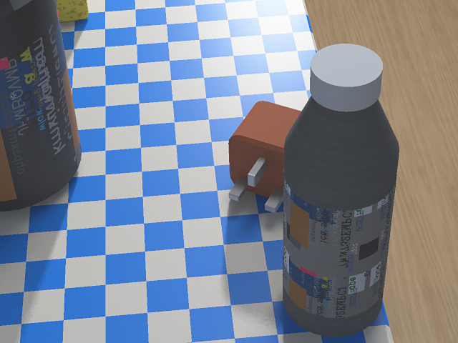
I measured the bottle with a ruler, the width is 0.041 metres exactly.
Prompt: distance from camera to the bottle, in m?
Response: 0.362 metres.

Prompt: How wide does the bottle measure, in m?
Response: 0.041 metres.

